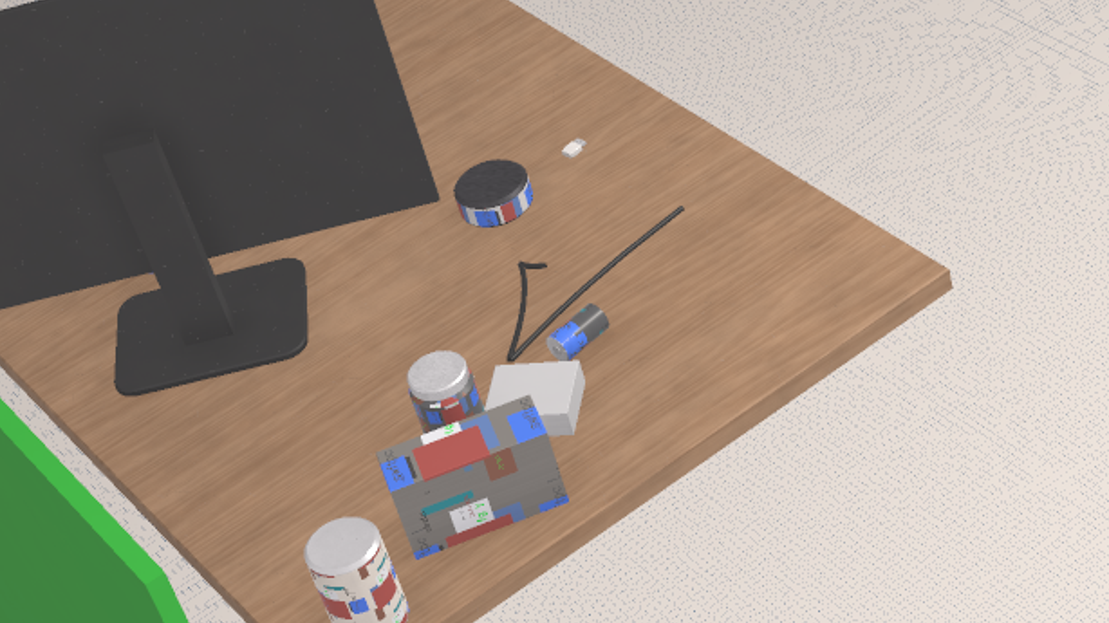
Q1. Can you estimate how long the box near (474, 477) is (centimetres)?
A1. 16 cm

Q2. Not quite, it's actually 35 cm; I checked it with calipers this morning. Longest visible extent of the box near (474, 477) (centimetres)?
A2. 35 cm

